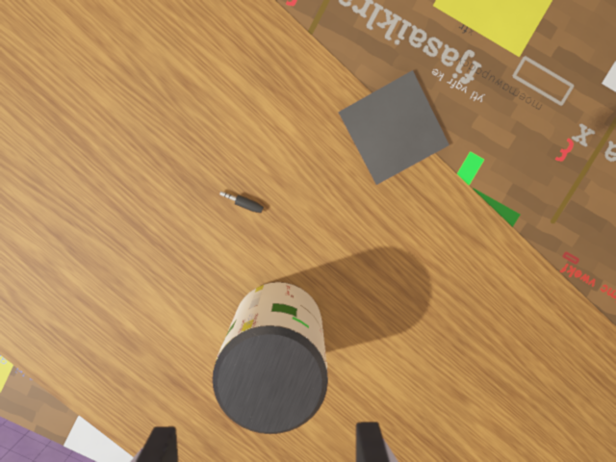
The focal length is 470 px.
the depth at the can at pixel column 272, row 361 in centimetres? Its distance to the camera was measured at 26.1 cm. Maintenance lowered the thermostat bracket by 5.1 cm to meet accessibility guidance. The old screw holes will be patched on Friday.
26.1 cm
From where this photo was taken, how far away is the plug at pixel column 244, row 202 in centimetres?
33.7 cm
